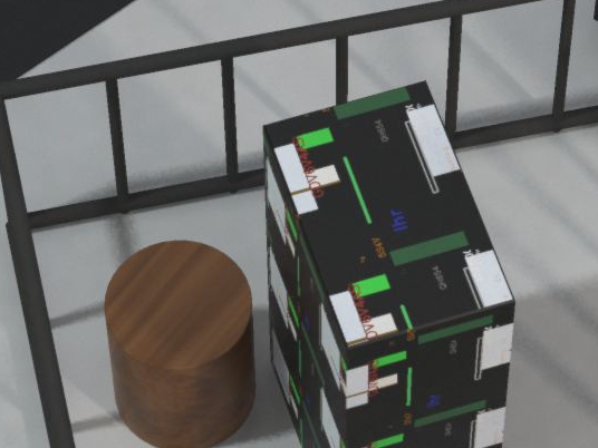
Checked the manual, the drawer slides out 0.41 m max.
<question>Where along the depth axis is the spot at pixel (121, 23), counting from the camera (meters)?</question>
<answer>1.5</answer>
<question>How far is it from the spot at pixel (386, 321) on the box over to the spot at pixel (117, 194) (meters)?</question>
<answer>0.25</answer>
